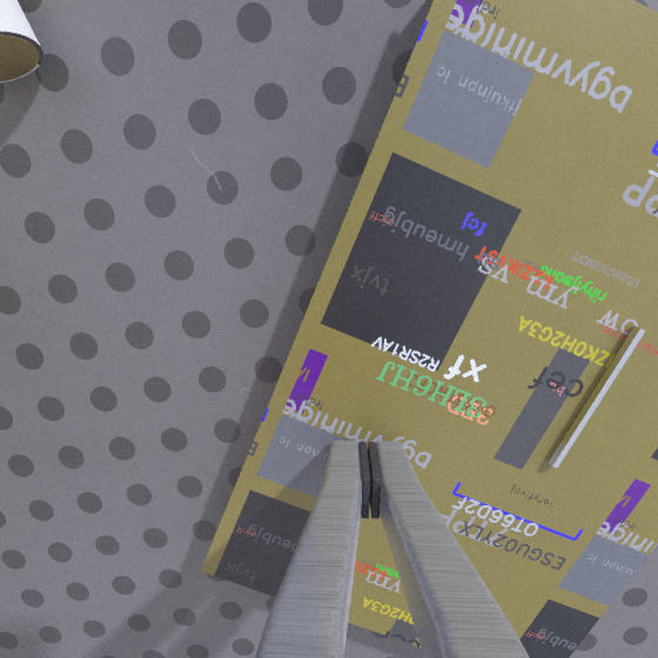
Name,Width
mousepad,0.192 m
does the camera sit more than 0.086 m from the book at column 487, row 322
yes
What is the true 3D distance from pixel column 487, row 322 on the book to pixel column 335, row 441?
Roughly 0.063 m.
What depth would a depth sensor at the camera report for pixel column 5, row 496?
Estimated at 0.171 m.
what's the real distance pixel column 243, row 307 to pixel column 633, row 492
It comes to 0.152 m.
